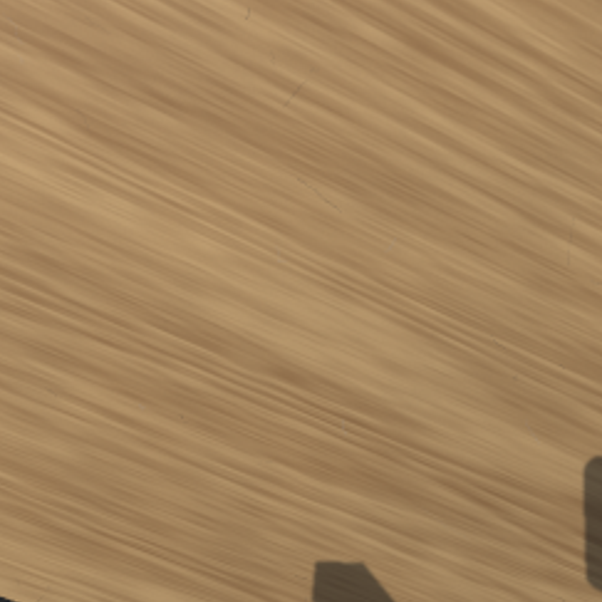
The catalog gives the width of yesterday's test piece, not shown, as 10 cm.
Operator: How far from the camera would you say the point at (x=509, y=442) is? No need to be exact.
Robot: 27 cm
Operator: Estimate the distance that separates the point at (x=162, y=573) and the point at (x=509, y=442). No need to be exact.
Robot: 12 cm
